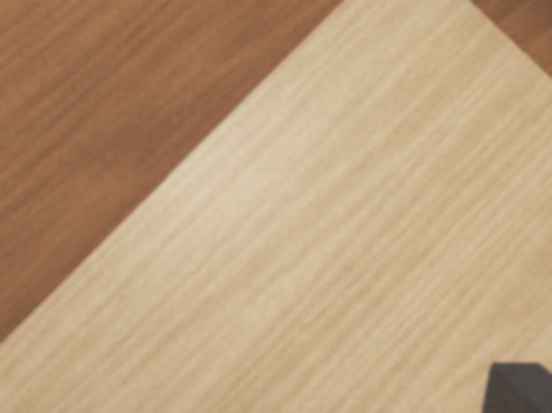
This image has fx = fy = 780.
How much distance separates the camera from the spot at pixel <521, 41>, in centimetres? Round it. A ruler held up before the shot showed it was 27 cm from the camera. Based on your figure, 27 cm.
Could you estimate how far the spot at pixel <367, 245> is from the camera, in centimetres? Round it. Depth: 26 cm.
